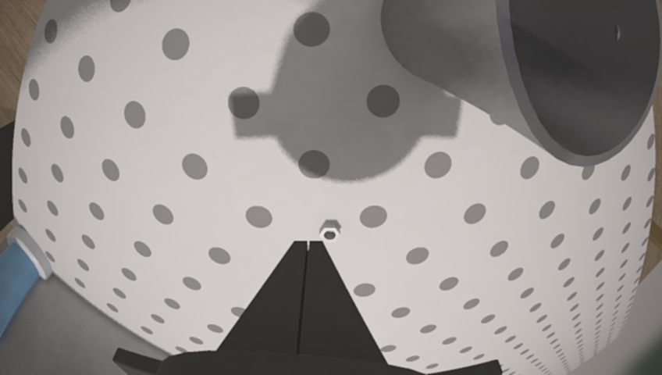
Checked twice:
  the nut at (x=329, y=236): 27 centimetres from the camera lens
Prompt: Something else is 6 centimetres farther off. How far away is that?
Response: 33 centimetres.

